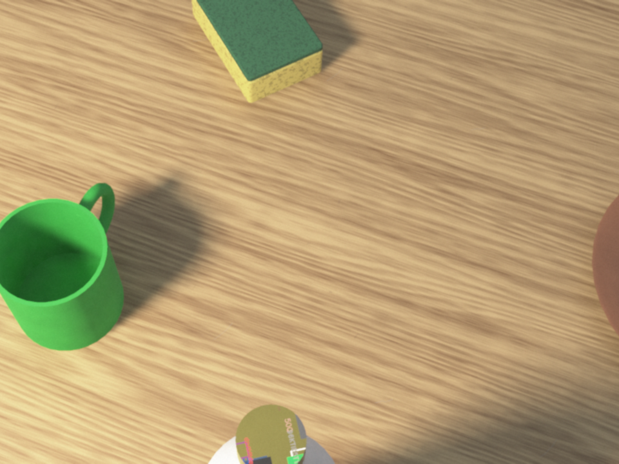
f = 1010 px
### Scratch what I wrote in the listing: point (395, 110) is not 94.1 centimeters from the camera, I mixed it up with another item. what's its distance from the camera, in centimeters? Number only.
86.1

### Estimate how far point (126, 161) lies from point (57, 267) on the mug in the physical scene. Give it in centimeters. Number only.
10.8

